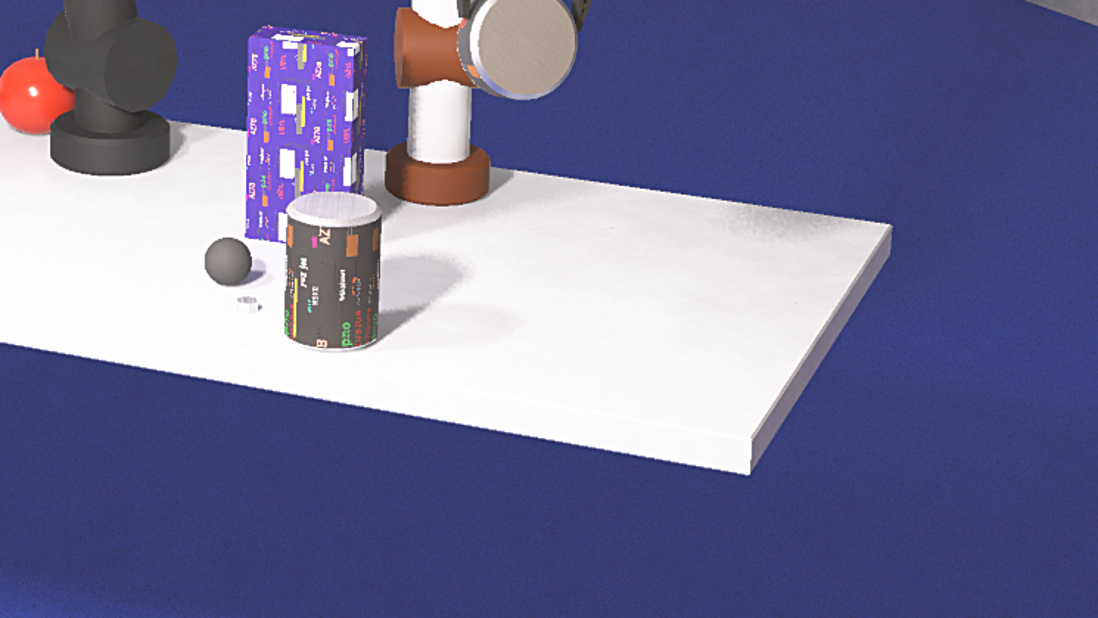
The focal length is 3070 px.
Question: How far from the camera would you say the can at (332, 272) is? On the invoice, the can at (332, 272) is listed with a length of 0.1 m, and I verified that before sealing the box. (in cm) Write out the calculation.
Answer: Actual size ≈ 10.0 cm (from the question)
Opposite edges: (330, 352), (334, 192)
Size in pixels = √((334 - 330)² + (352 - 192)²) = 160 px
Distance from the camera = focal length · actual size / size in pixels = 3070 · 10.0 / 160 = 191.9 cm
